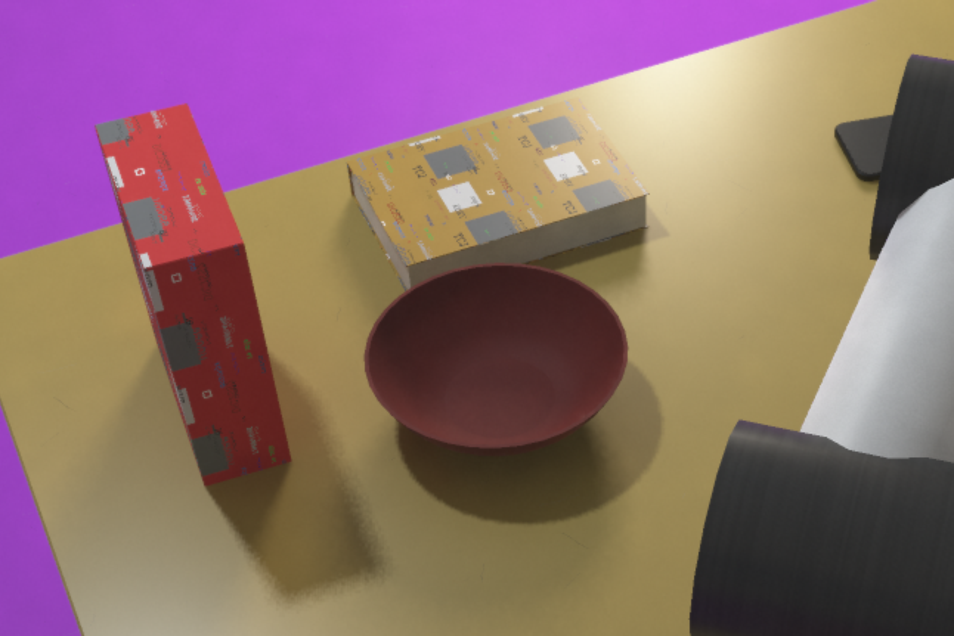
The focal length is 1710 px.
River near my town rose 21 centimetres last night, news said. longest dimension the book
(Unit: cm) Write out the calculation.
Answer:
Distance ~ 135.1 cm
Edge pixels: (372, 230), (624, 160)
Apparent size = sqrt((624 - 372)**2 + (230 - 160)**2) = 262 px
Physical size = distance * apparent size / focal length = 135.1 * 262 / 1710 = 20.7 cm
